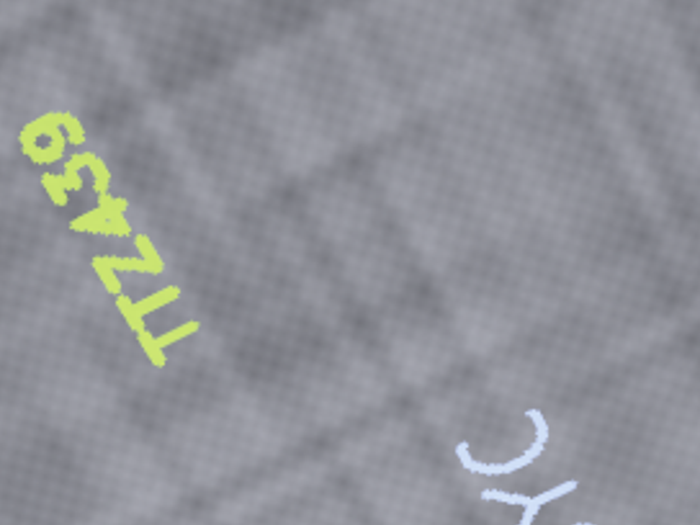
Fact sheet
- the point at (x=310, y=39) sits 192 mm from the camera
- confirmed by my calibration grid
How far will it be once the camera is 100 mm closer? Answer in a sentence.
That would be 92 mm.
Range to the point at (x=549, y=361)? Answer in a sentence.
The depth is 201 mm.
